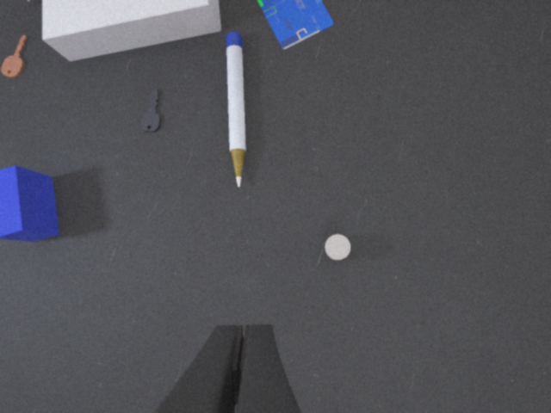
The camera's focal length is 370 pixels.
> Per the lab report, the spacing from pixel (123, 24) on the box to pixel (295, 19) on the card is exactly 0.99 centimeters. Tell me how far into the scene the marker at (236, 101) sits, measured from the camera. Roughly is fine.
33 centimeters.
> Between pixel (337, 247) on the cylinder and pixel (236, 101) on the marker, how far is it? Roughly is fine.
16 centimeters.
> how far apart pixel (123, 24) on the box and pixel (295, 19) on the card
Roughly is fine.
0.99 centimeters can't be right. It looks like about 16 centimeters.
